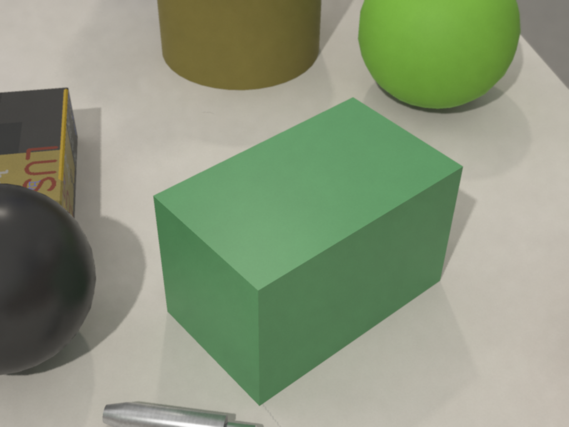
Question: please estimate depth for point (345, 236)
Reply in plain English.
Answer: The depth is 27 centimetres.

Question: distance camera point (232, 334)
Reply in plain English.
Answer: Roughly 28.2 centimetres.

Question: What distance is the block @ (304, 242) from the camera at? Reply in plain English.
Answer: Depth: 26.7 centimetres.

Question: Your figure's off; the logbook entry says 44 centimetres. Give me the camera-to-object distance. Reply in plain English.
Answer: The depth is 44 centimetres.

